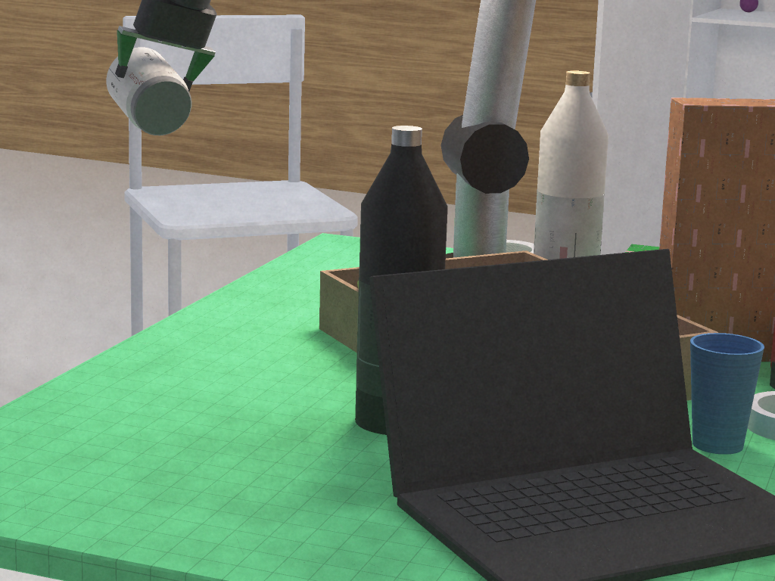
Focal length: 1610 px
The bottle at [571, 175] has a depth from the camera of 206 cm.
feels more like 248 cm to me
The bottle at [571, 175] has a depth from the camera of 206 cm.
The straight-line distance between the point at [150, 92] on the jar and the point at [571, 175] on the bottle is 54 cm.
